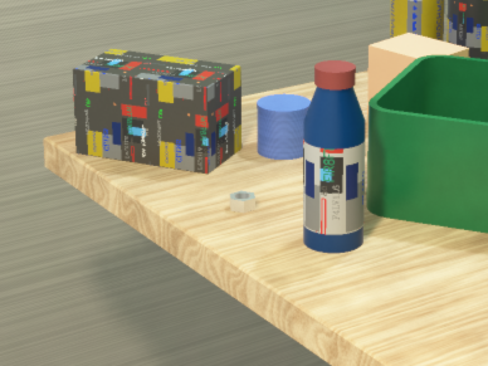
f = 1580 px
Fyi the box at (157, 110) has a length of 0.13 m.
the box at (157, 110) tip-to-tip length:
0.13 m.
